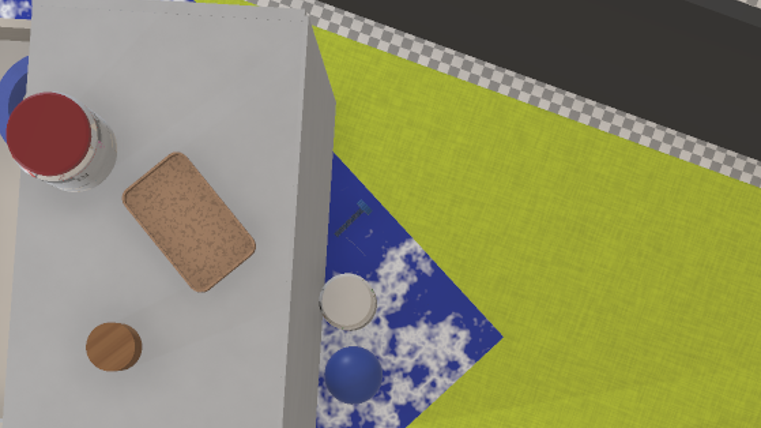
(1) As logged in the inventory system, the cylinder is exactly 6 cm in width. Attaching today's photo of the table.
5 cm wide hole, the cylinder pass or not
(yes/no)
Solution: no
